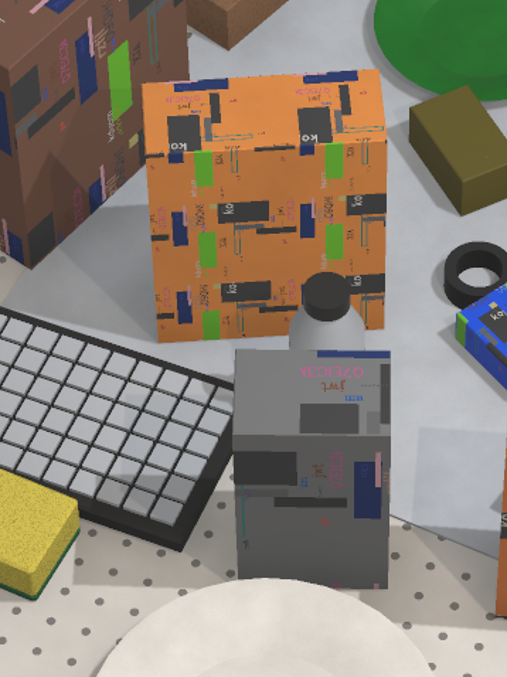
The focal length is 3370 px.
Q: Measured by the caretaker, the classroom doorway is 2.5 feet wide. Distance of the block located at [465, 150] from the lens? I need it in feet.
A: Approximately 7.6 feet
